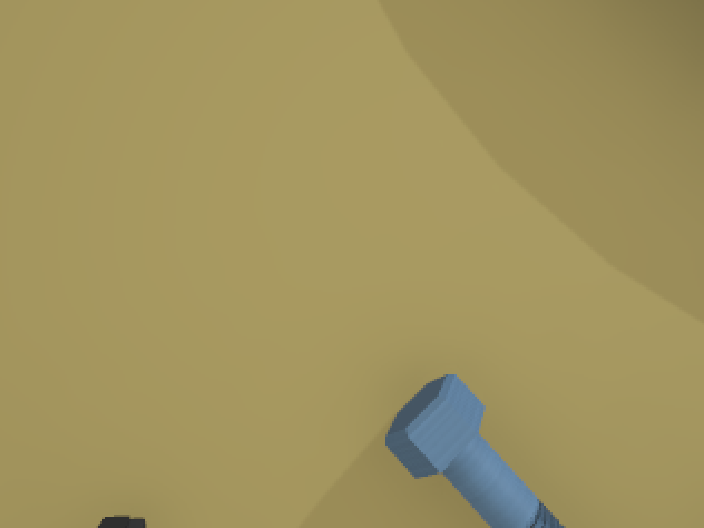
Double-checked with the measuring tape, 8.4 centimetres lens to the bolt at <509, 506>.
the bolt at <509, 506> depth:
8.4 centimetres
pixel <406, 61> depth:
9.3 centimetres
